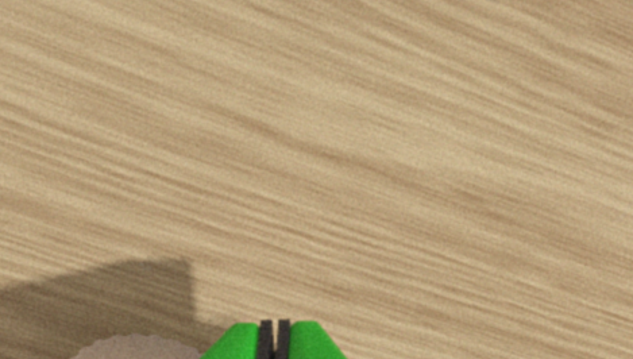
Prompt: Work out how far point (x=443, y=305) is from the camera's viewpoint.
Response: Point (x=443, y=305) sits 153 mm from the camera.

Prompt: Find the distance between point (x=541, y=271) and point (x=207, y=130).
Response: In the real scene, point (x=541, y=271) and point (x=207, y=130) are separated by 64 mm, point to point.

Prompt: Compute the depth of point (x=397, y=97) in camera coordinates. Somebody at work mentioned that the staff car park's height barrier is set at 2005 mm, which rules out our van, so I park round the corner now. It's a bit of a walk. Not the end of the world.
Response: The scene depth at point (x=397, y=97) is 132 mm.

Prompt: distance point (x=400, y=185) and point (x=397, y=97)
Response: Measured point to point, point (x=400, y=185) and point (x=397, y=97) are 16 mm apart.

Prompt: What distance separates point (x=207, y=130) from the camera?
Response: The camera is separated from point (x=207, y=130) by 137 mm.

